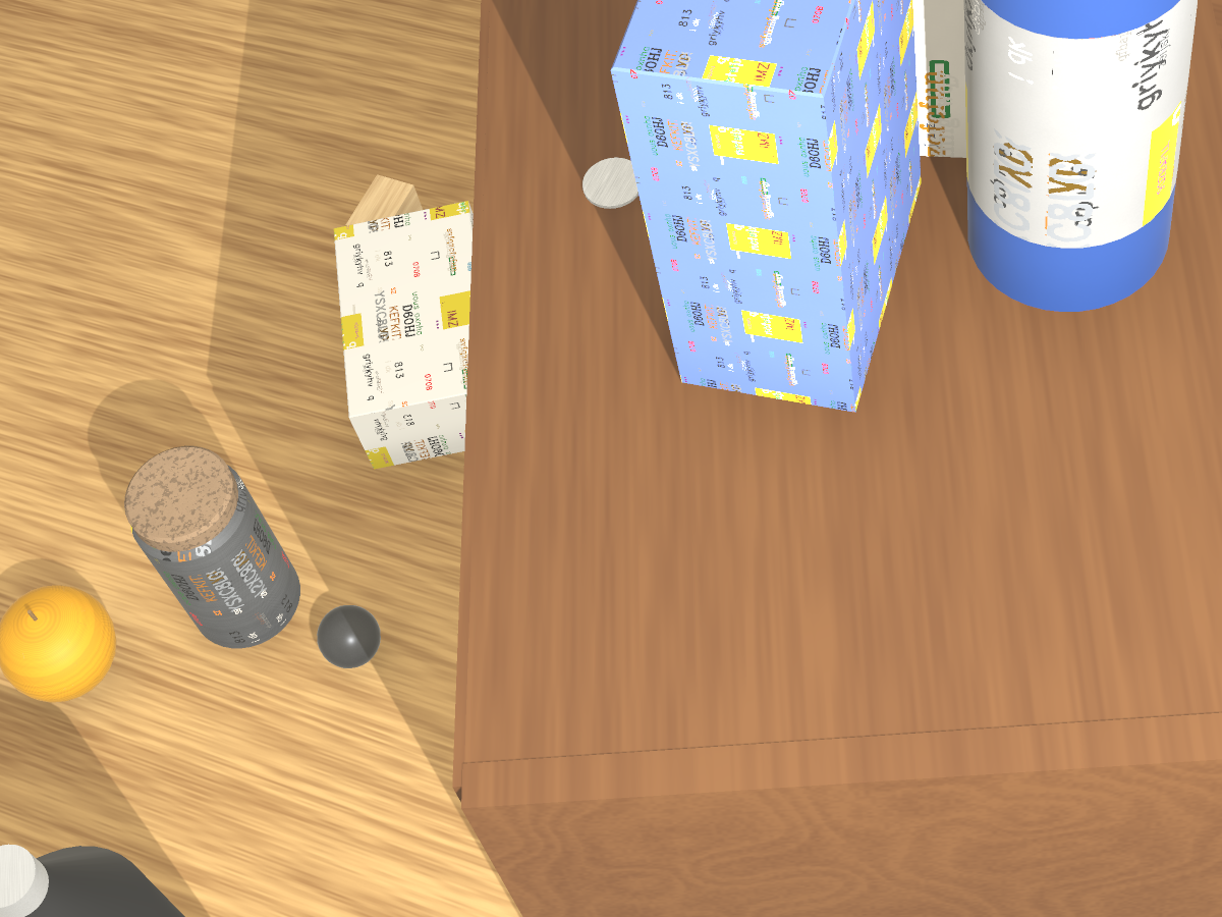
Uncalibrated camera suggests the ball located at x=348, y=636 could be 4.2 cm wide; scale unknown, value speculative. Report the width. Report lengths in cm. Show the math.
Distance from the camera ≈ 130.7 cm
Opposite edges: (317, 636), (380, 636)
Size in the image = 380 − 317 = 63 px
Focal length ≈ 2100 px
Real size = distance from the camera × size in the image ÷ focal length = 130.7 × 63 ÷ 2100 = 3.9 cm
